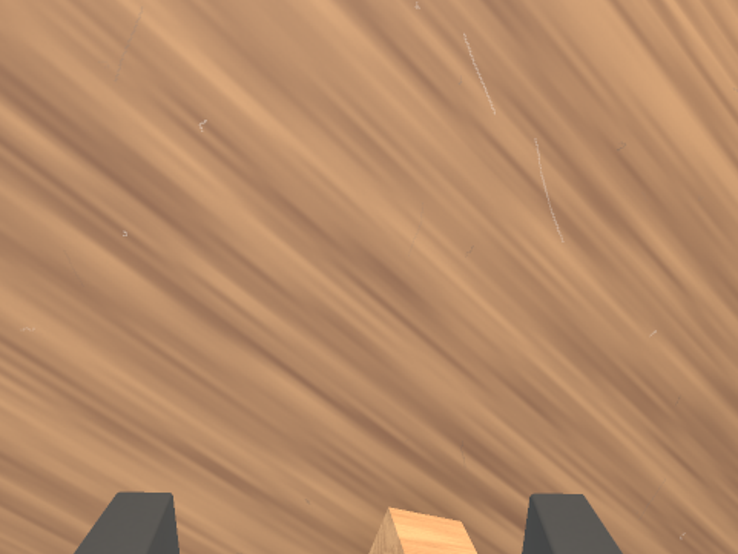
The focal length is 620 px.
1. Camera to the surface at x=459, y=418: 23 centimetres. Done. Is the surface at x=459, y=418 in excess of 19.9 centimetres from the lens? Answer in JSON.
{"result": true}
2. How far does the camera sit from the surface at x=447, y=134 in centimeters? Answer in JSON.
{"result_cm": 19.9}
